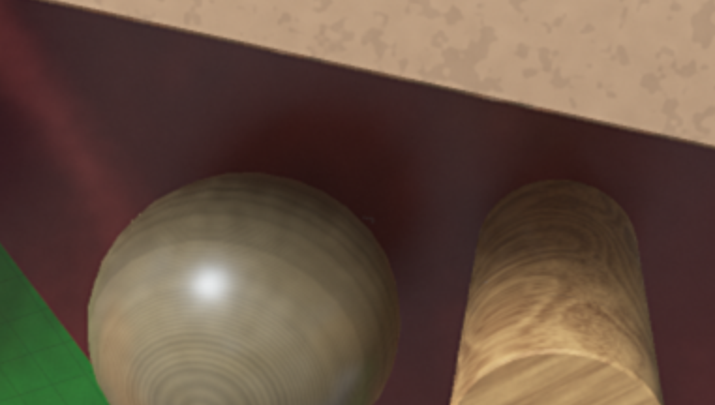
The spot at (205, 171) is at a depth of 0.243 m.
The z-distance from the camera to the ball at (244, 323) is 0.185 m.
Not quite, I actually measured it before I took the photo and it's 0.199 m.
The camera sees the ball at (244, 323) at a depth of 0.199 m.
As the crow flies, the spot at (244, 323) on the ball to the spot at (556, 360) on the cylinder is 0.065 m.
